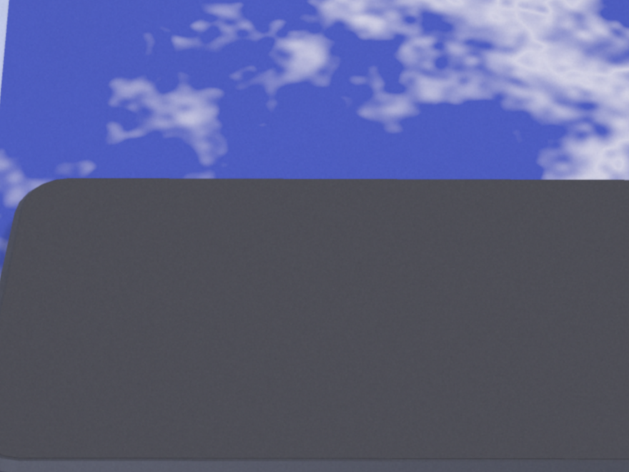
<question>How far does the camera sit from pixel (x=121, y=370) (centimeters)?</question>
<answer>23.4</answer>
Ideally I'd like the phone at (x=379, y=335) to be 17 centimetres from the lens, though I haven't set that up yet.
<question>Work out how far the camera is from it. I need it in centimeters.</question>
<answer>23.9</answer>
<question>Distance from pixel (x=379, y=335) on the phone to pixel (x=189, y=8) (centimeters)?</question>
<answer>11.7</answer>
